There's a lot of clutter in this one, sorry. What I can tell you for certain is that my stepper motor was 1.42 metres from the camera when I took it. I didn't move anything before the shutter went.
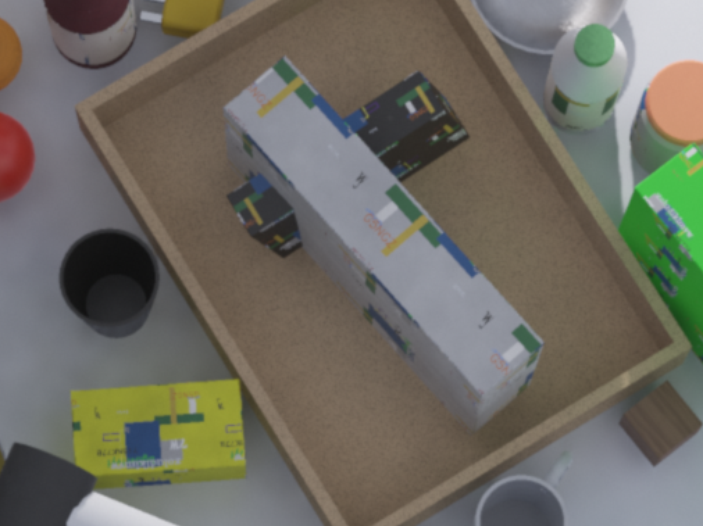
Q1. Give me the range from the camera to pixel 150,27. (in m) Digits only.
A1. 2.94

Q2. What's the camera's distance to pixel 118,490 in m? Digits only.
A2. 2.86

